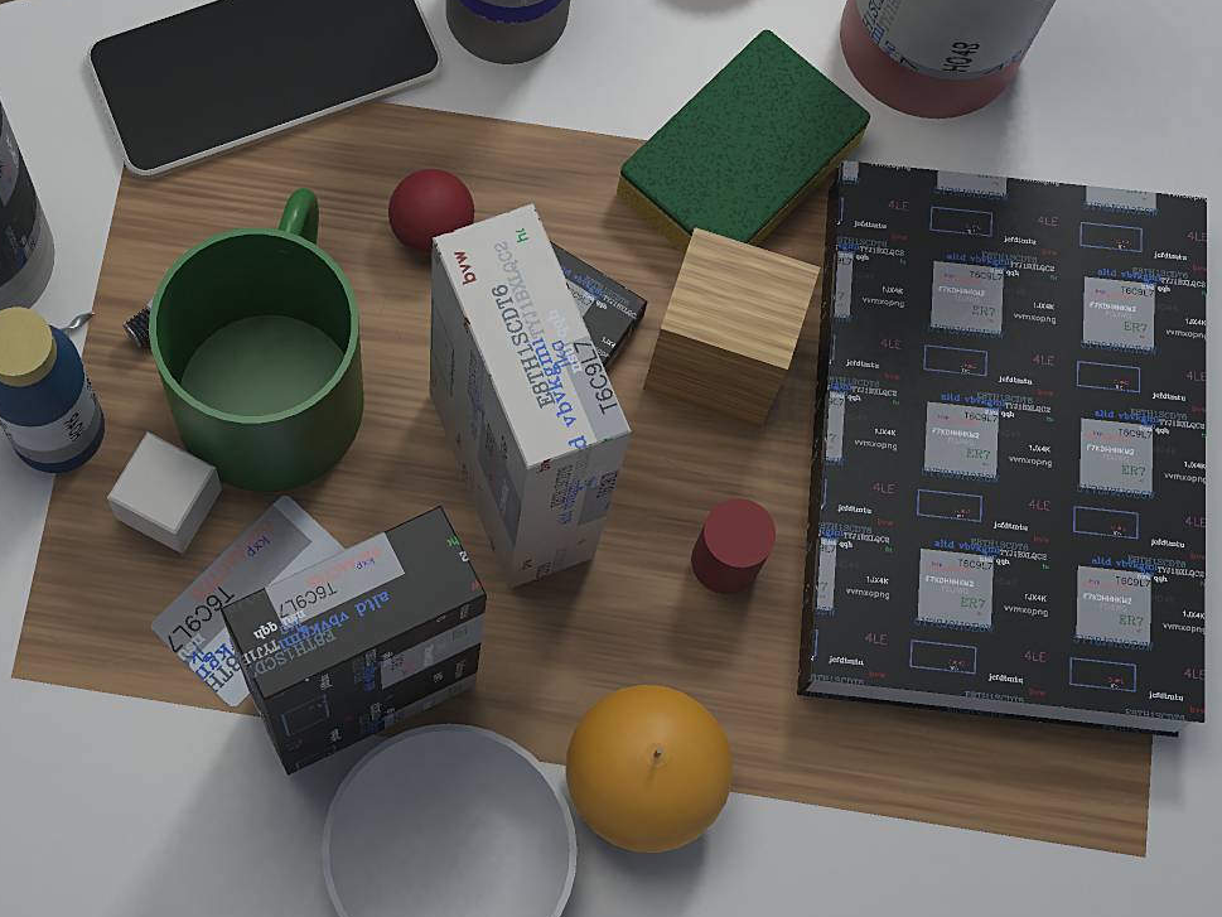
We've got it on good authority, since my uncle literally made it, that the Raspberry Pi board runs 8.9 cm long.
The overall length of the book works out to 25 cm.
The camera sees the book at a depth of 96 cm.
